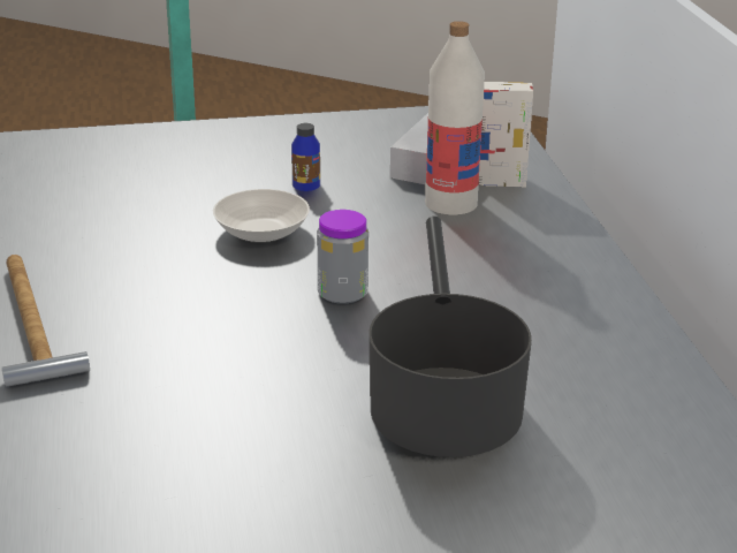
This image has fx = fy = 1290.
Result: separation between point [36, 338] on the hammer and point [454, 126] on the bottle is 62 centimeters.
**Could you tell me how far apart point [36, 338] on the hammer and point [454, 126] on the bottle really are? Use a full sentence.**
From point [36, 338] on the hammer to point [454, 126] on the bottle it is 62 centimeters.

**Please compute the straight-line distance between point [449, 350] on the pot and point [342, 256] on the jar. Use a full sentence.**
Taking depth into account, point [449, 350] on the pot and point [342, 256] on the jar are 19 centimeters apart.

